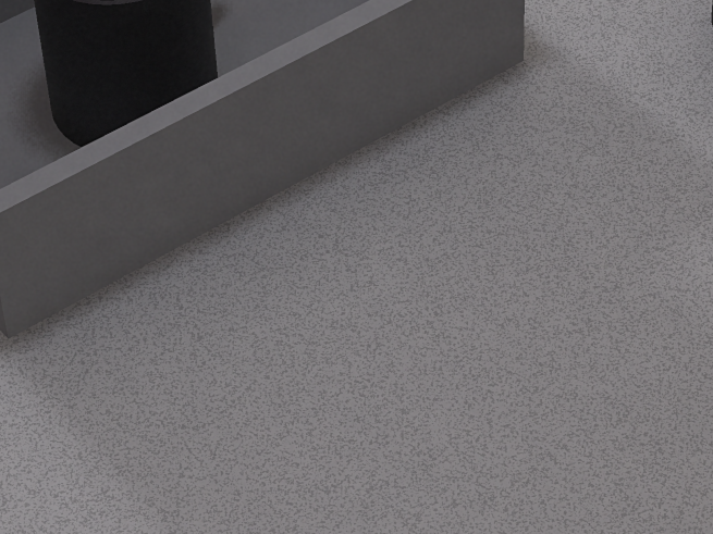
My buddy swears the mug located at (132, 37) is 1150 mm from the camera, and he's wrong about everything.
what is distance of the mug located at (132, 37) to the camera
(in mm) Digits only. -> 1186
